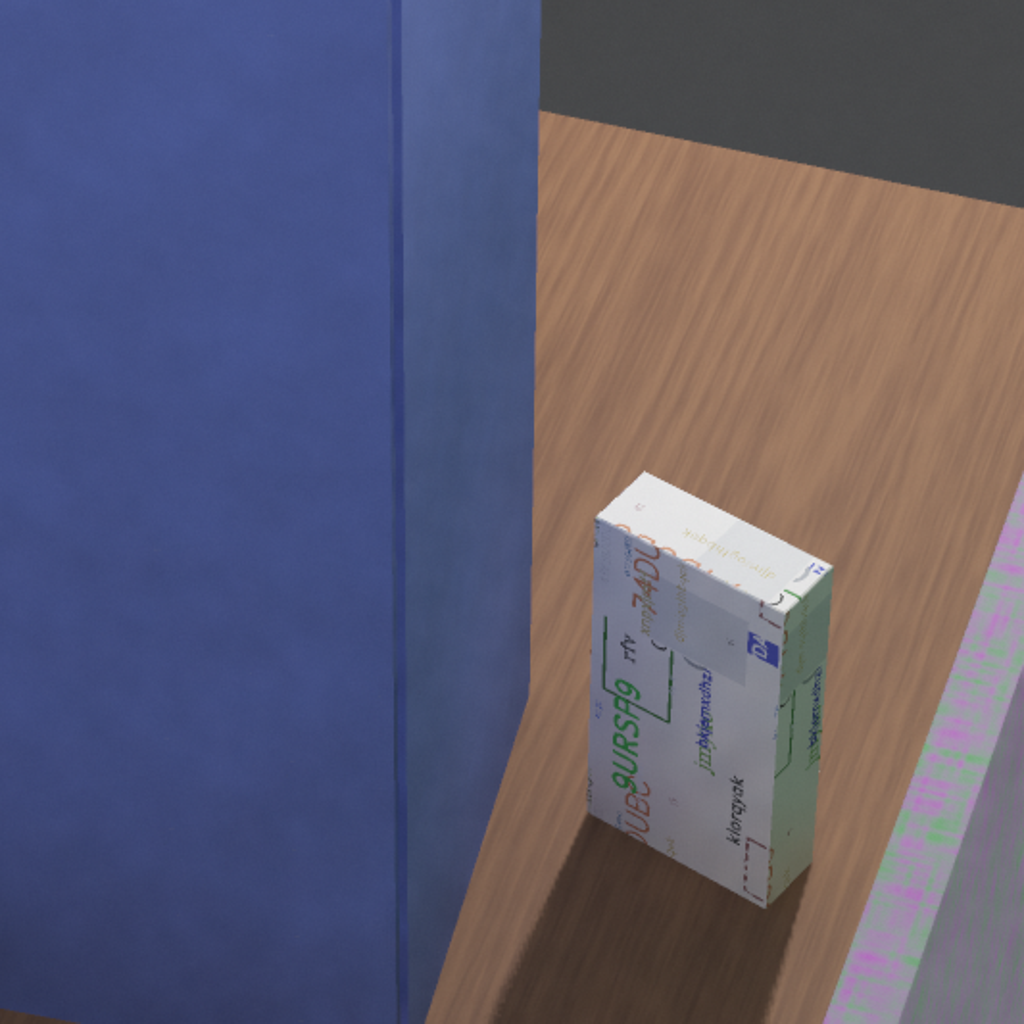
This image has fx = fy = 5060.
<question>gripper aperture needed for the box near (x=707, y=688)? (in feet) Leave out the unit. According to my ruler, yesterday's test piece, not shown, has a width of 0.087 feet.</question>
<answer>0.3</answer>
